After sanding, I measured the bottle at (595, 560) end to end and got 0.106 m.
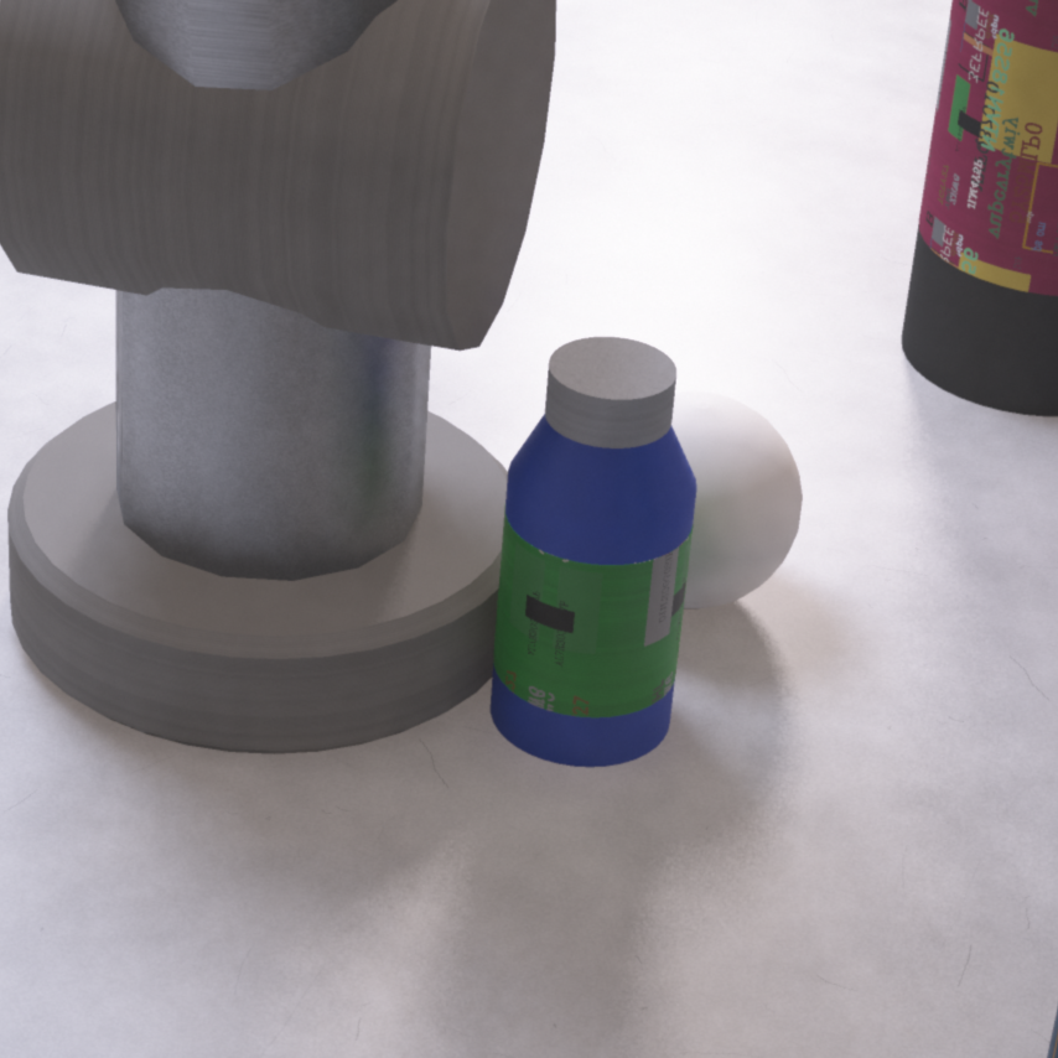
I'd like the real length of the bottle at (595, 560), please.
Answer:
0.106 m.
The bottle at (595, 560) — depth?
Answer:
0.717 m.
